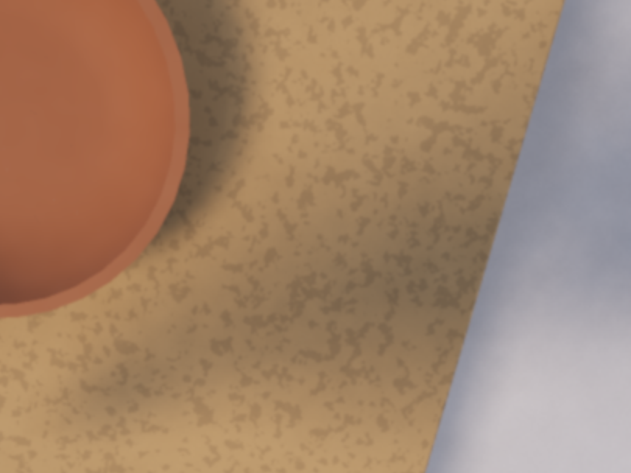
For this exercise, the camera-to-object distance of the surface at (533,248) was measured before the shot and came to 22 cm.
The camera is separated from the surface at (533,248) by 22 cm.
